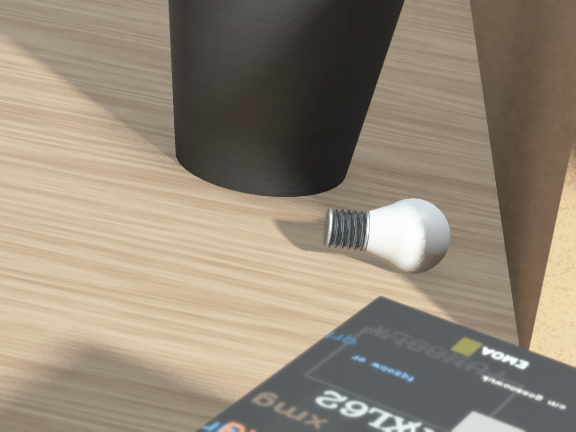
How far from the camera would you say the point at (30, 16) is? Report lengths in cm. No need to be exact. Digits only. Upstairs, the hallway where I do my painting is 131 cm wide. 73
